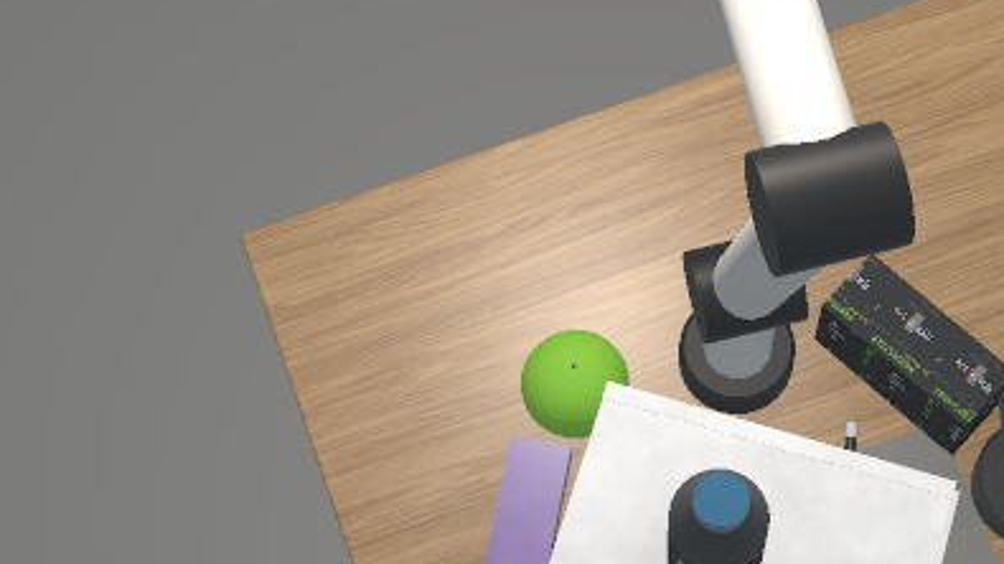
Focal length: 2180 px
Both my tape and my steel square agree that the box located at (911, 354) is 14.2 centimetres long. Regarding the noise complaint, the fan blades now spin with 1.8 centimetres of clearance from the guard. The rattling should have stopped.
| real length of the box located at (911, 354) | 14.2 centimetres |
